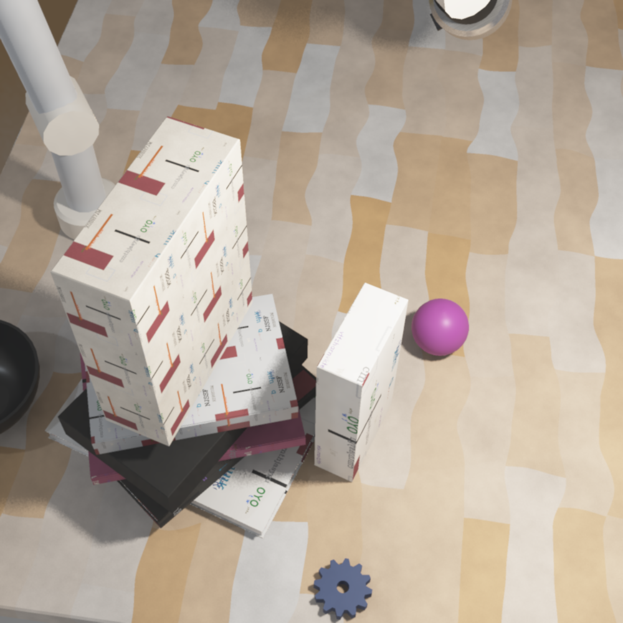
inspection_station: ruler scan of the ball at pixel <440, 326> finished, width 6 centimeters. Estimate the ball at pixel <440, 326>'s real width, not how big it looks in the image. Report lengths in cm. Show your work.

Real size ~ 6.0 cm, as given
There's nothing to calculate: the width is 6.0 cm.
